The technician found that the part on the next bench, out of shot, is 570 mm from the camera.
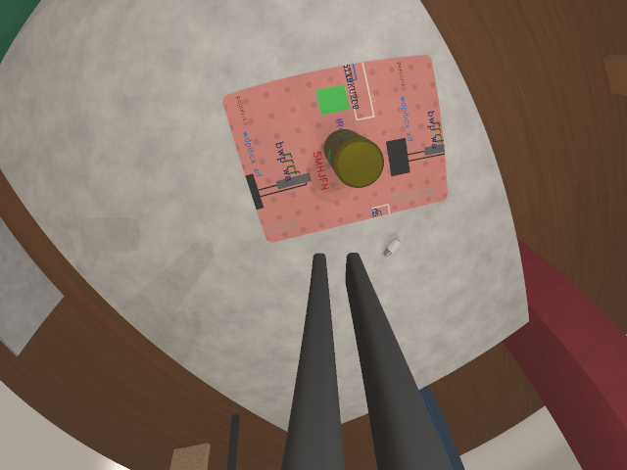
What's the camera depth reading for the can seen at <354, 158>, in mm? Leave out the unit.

357

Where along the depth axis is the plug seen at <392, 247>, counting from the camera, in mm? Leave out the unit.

543

